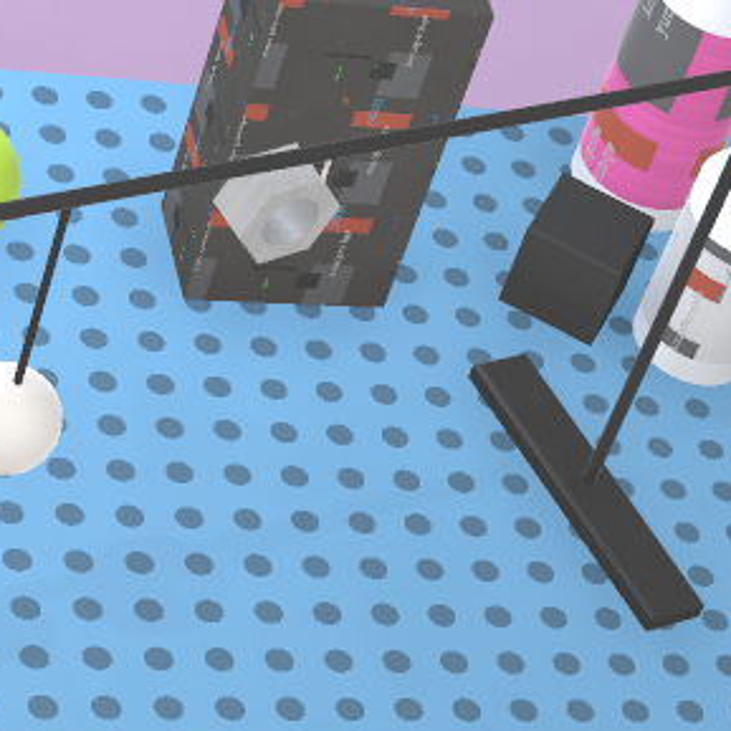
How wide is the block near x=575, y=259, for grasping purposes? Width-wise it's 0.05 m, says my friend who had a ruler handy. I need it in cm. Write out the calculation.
True size = 5.0 cm, as given
No estimate is needed, so the answer is 5.0 cm.
